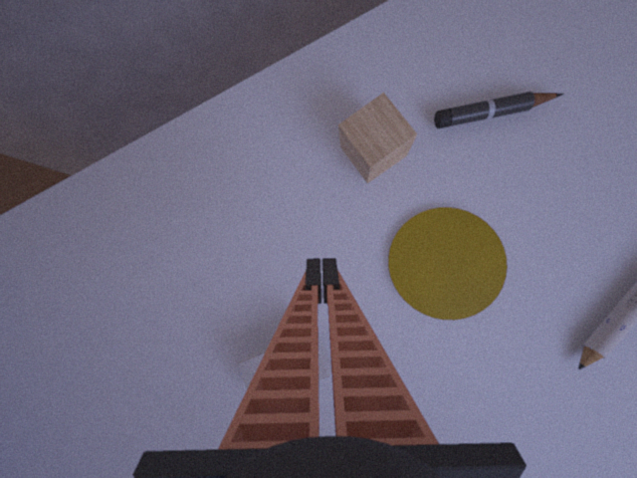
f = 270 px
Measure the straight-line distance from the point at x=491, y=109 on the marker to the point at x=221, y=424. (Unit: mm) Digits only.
387
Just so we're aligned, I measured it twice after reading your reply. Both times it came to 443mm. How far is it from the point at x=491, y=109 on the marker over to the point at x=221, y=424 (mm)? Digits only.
443
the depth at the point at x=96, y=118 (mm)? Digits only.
755
